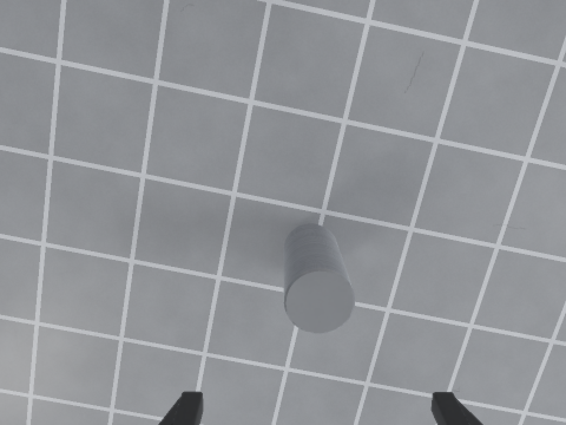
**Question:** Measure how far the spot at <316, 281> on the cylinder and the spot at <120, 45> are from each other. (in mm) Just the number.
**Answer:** 155

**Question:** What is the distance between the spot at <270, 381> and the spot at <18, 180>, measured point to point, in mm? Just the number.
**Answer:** 185

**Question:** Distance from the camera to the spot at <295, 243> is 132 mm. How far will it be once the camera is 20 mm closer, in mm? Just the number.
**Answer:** 112

